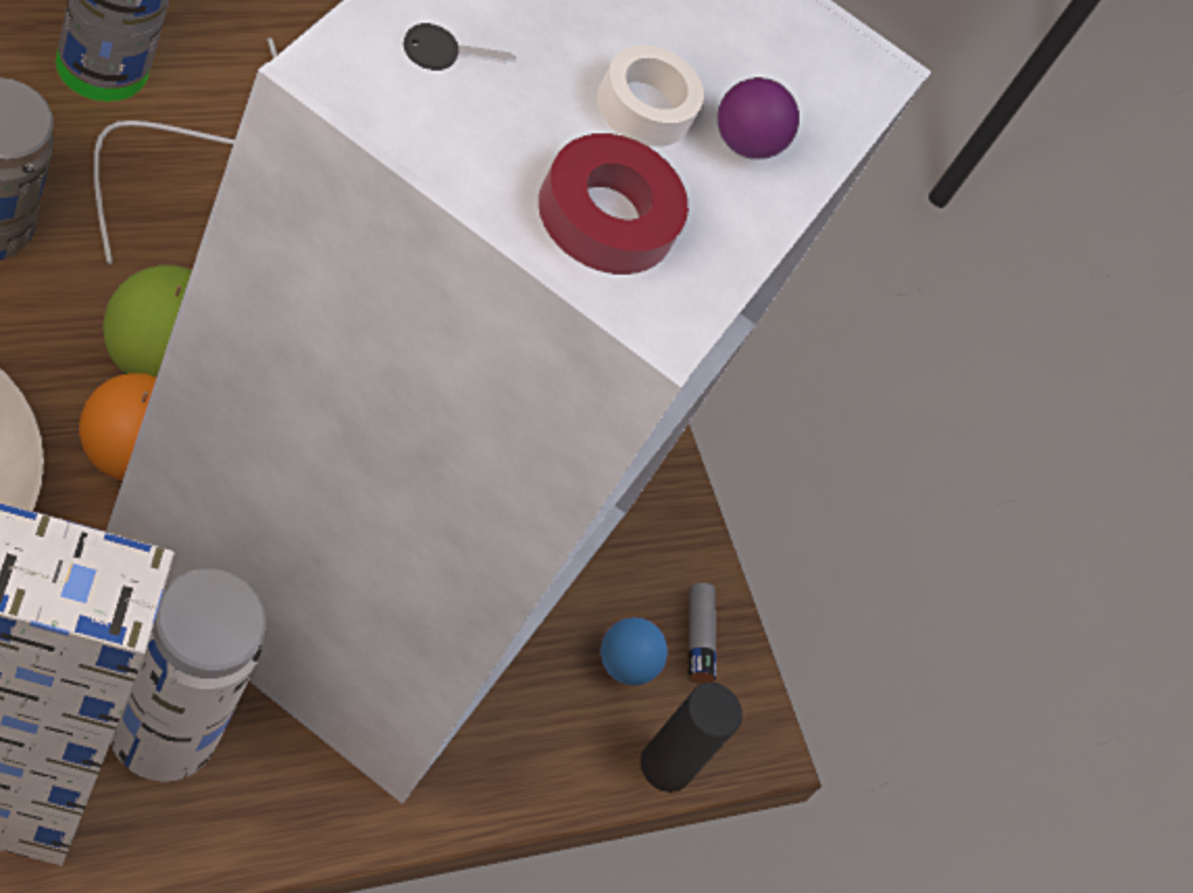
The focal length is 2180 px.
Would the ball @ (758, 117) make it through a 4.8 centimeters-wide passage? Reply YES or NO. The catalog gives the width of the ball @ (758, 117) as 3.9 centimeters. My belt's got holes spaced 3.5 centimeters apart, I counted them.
YES
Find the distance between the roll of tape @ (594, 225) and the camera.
98.9 centimeters
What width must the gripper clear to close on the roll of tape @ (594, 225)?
6.6 centimeters
